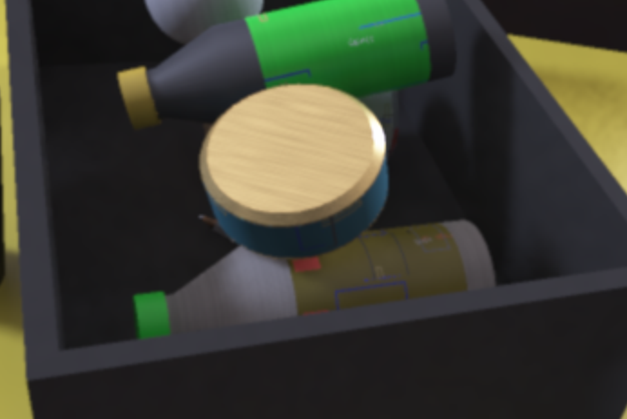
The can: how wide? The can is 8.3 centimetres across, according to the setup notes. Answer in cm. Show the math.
True size ≈ 8.3 cm (your figure)
Answer: 8.3 cm
